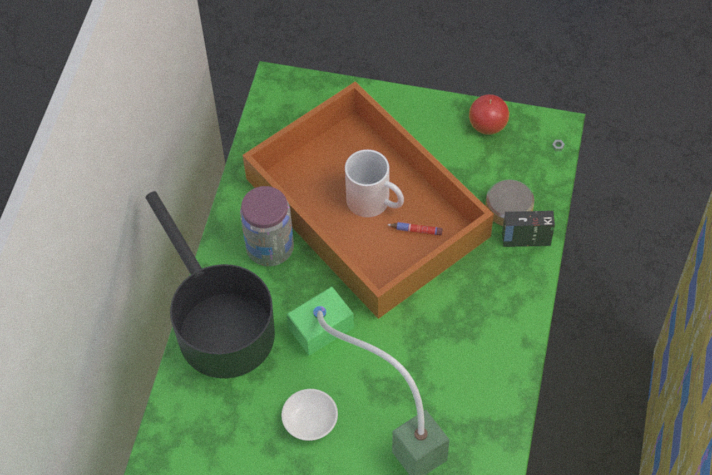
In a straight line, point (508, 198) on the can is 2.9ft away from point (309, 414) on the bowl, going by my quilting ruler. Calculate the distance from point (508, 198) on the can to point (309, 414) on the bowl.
2.9ft
